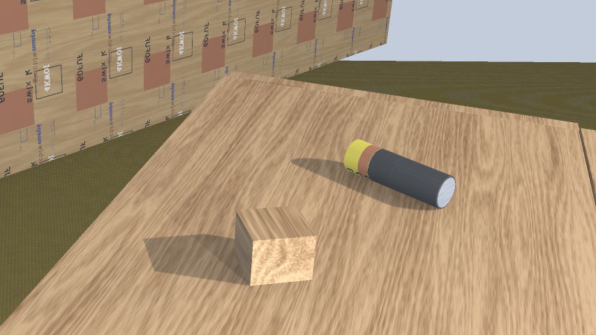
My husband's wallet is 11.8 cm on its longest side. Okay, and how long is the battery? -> 7.2 cm
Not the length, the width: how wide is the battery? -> 2 cm
